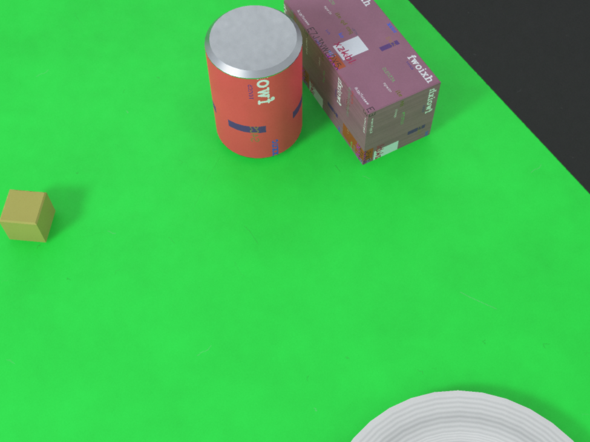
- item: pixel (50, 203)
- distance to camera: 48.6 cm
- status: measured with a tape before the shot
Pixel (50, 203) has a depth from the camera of 48.6 cm.
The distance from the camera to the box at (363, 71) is 48.4 cm.
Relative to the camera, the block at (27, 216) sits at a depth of 46.9 cm.
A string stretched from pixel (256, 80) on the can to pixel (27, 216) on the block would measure 15 cm.
